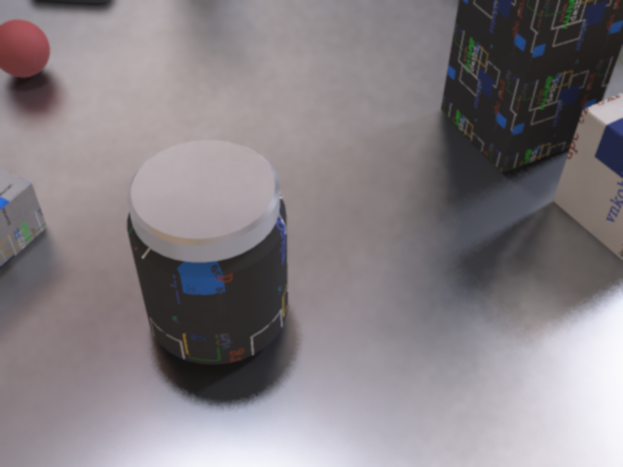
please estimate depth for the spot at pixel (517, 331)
0.417 m
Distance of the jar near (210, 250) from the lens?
0.335 m
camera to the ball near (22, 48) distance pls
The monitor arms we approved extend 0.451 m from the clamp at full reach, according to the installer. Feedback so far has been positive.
0.539 m
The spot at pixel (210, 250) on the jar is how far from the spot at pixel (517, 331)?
0.18 m
